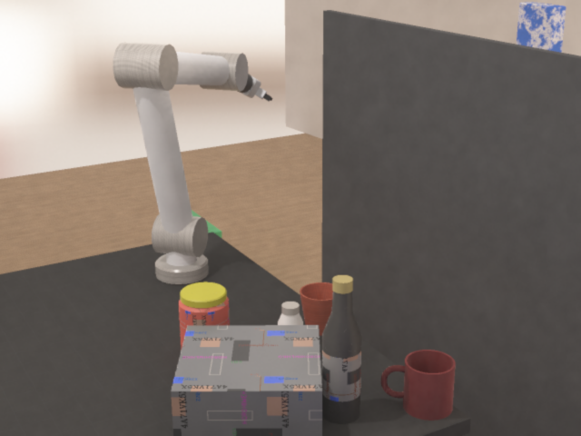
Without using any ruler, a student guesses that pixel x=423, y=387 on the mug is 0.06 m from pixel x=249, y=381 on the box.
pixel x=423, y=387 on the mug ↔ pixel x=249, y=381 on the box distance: 0.27 m
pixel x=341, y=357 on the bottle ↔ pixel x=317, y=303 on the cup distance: 0.29 m
